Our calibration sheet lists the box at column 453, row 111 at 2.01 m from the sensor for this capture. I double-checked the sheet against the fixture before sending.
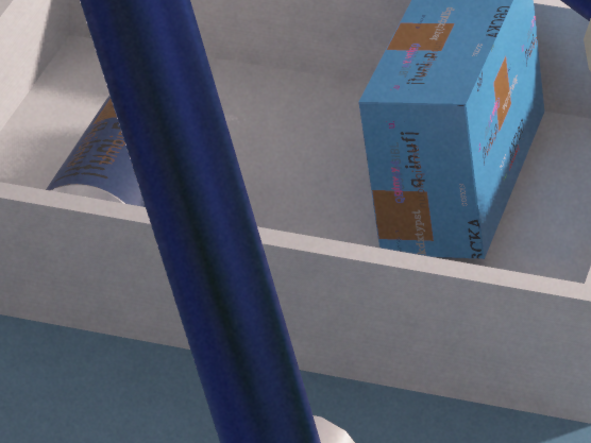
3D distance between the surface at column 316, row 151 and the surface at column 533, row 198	0.18 m
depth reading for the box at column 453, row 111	2.01 m
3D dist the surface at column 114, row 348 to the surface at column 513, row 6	0.42 m
